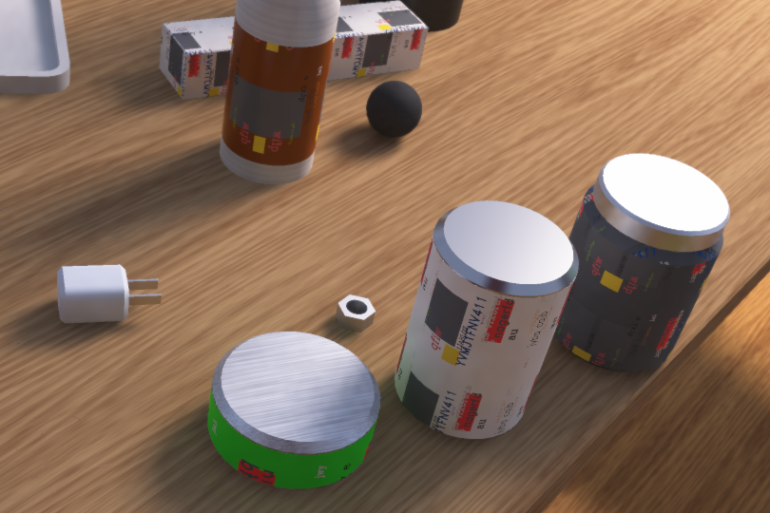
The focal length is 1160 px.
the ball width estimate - 3.8 cm
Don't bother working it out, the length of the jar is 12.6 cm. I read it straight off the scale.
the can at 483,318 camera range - 56.2 cm
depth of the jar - 62.8 cm
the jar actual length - 12.6 cm
